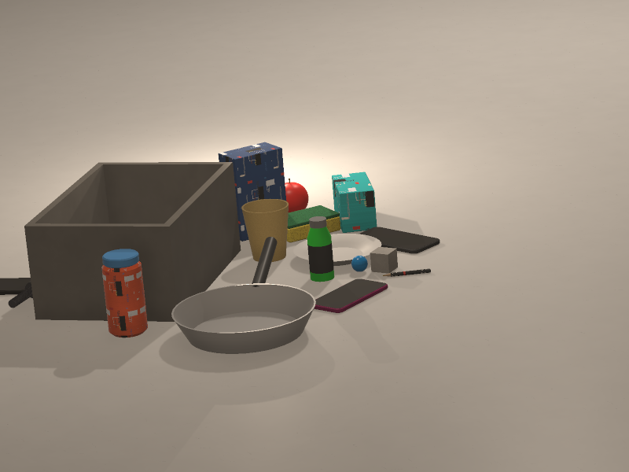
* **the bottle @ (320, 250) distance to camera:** 4.05 meters
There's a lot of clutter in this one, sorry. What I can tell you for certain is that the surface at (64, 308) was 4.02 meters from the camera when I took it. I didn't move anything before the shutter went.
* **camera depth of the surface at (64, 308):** 4.02 meters
